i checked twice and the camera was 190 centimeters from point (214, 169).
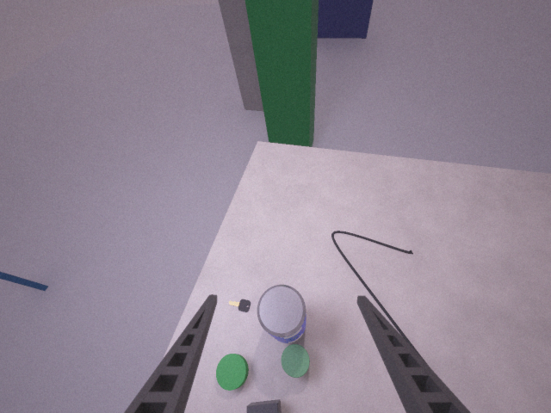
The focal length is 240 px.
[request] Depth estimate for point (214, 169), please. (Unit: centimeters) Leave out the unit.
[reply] 190
